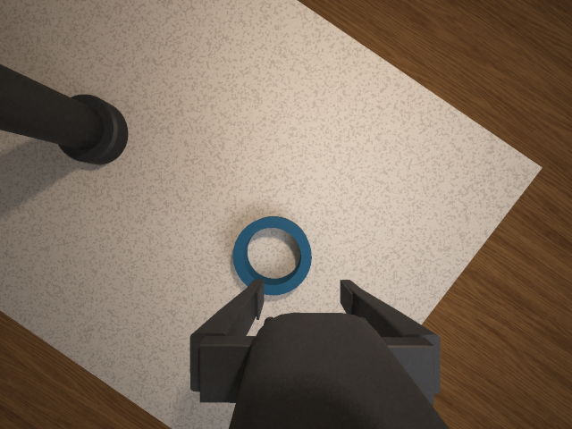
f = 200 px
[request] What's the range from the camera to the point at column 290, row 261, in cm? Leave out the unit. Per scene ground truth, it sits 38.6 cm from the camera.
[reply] 38.6
